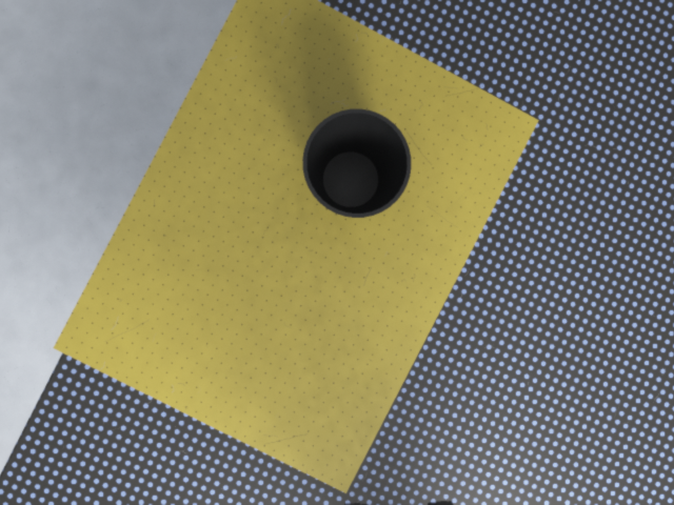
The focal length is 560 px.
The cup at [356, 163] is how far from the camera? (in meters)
0.498 m.
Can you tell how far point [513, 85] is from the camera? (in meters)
0.505 m.
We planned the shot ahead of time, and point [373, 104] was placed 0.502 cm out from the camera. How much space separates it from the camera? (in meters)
I think there's been a mix-up: it looks like 0.502 m, not 0.502 cm.
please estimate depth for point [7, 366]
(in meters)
1.423 m.
